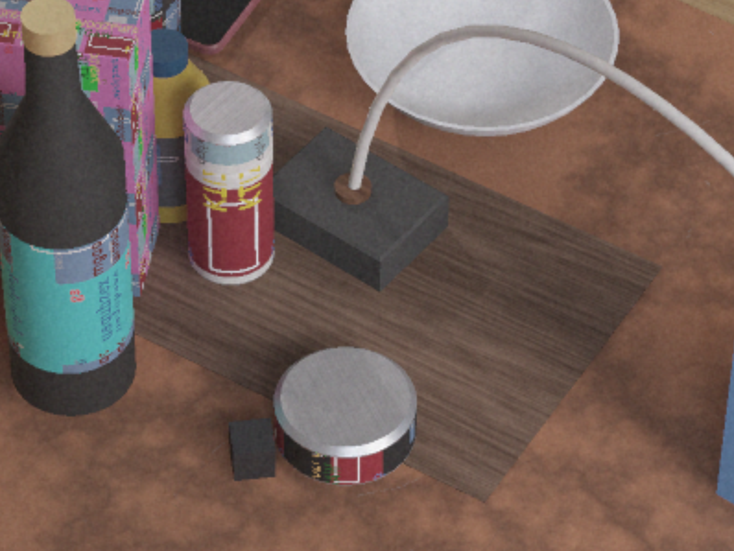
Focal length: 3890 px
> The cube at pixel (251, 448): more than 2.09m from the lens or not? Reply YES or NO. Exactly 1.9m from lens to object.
NO
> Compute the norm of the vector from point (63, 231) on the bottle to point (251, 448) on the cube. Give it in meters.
0.15
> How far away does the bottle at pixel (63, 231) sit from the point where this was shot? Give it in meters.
1.84
